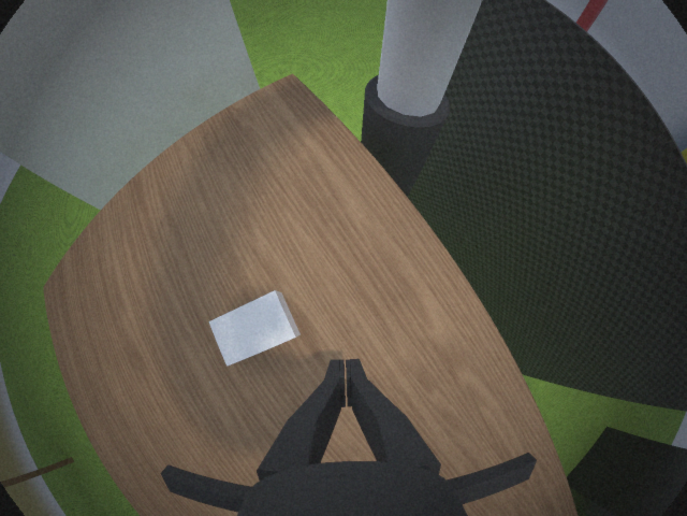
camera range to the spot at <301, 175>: 8.6 in
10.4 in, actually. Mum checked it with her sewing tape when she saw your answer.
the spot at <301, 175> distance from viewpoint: 10.4 in
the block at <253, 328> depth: 8.2 in
